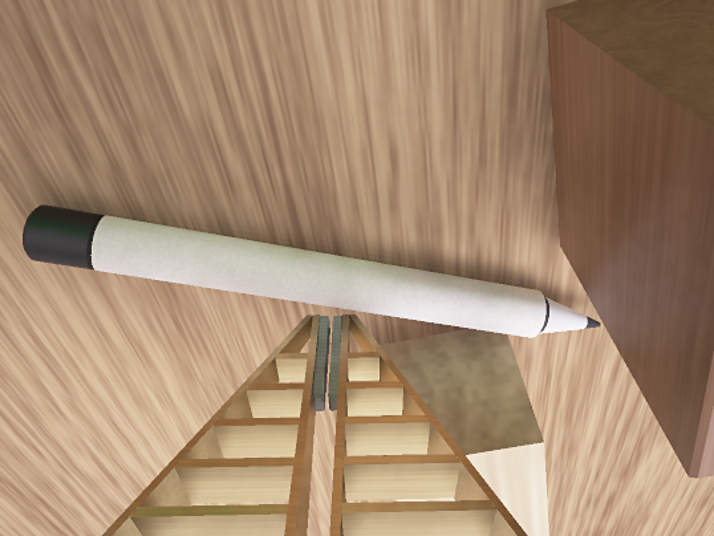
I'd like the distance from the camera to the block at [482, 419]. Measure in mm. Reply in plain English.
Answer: Close to 124 mm.
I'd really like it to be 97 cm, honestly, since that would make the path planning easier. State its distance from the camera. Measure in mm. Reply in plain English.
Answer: Roughly 124 mm.
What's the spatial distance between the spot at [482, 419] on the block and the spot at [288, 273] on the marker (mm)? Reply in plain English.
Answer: The distance is about 58 mm.
